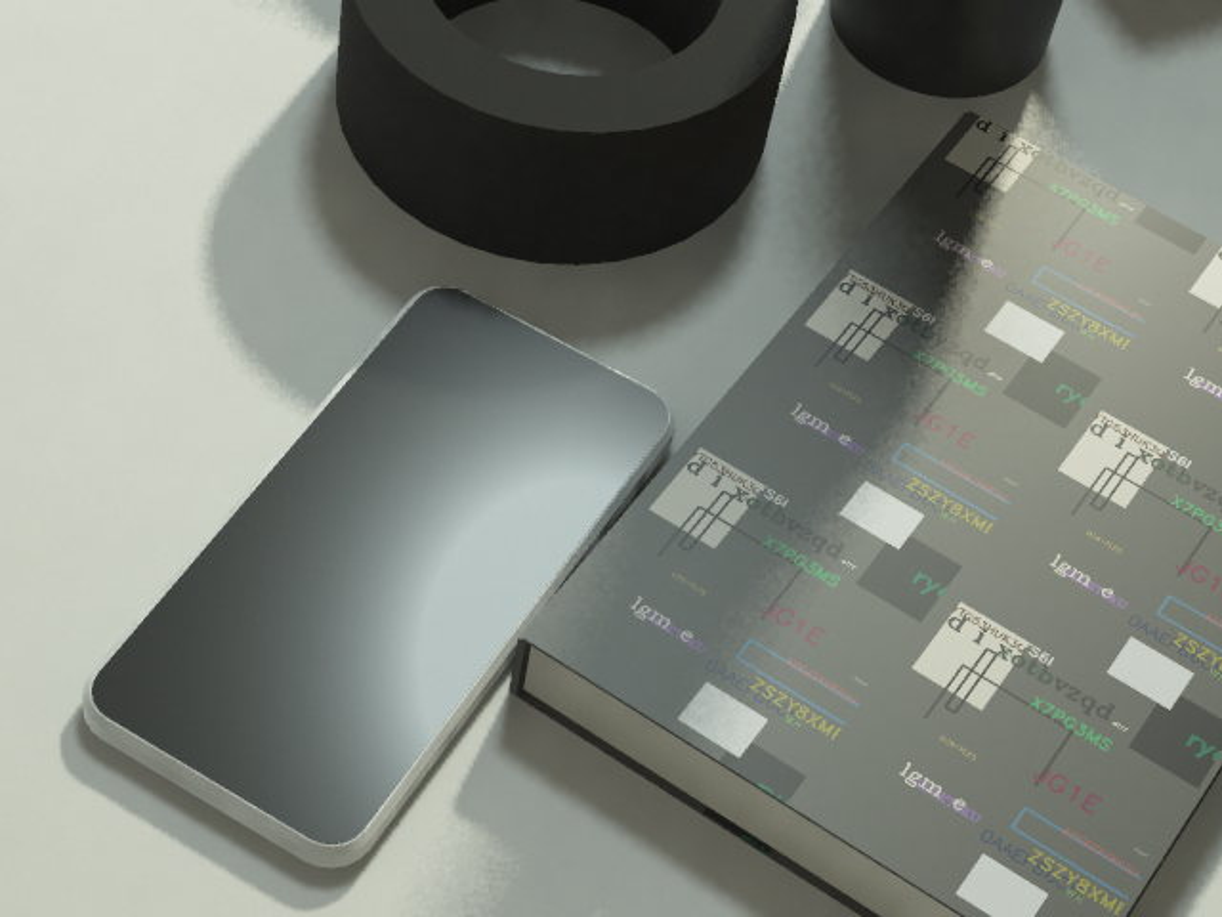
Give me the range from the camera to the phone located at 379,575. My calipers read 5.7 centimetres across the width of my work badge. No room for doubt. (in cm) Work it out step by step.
Actual size ~ 7.3 cm
Endpoints: (260, 476), (507, 661)
Size in the image = sqrt((507 - 260)**2 + (661 - 476)**2) = 309 px
Focal length ~ 2910 px
Depth = focal length * actual size / size in the image = 2910 * 7.3 / 309 = 68.7 cm
